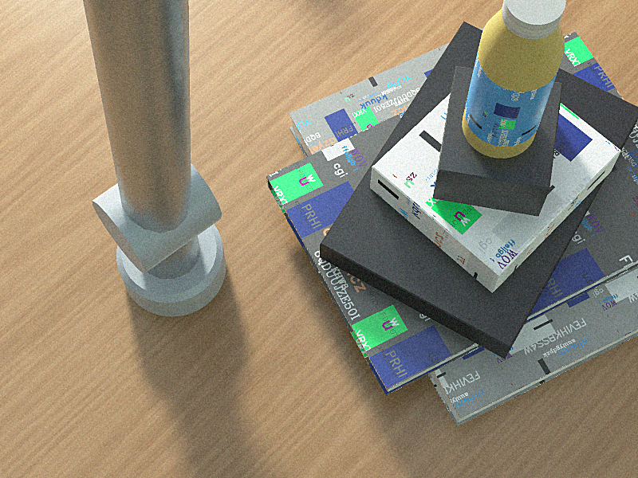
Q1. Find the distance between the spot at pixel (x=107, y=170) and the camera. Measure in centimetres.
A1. 85.8

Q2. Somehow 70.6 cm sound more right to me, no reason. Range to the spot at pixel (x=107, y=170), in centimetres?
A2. 85.8

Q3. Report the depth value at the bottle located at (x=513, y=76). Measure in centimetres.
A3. 63.1

